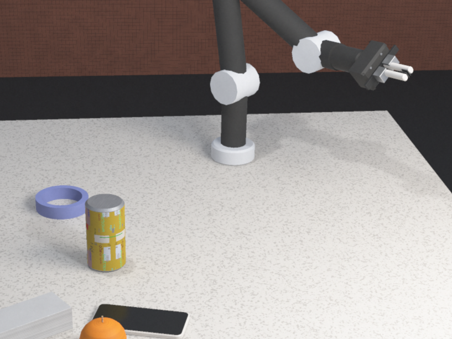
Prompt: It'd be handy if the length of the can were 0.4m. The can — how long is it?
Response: 0.13m.

